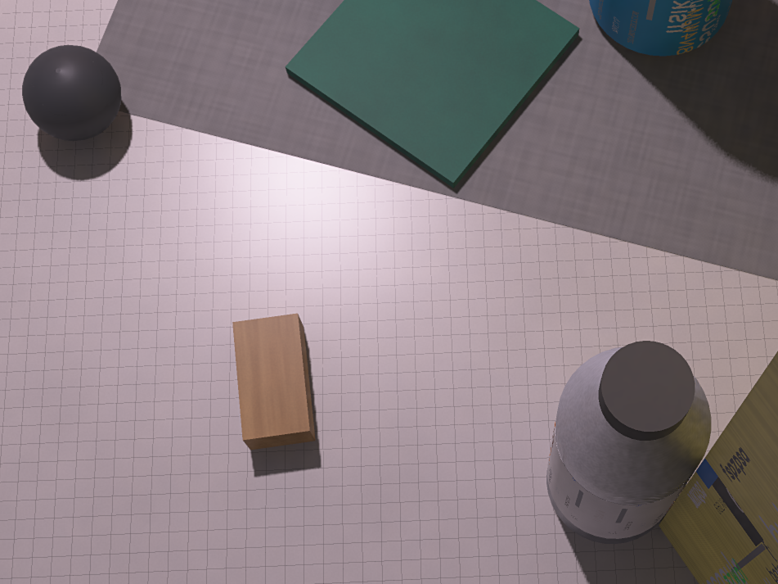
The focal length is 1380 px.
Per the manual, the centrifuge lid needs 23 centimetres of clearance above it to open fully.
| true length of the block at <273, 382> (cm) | 5.5 |
